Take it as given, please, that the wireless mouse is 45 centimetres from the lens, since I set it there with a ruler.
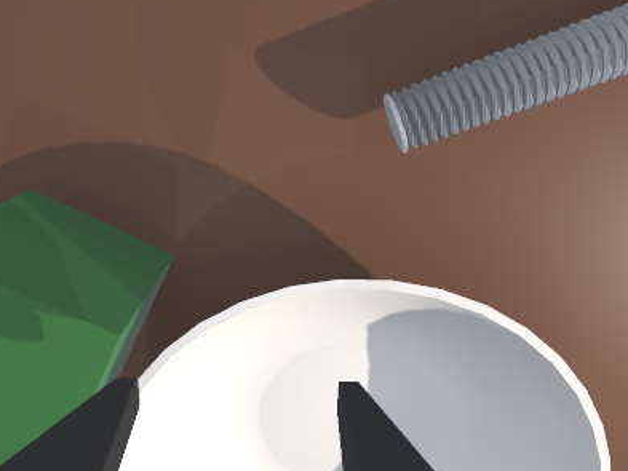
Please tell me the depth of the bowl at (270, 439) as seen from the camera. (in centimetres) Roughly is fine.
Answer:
21 centimetres
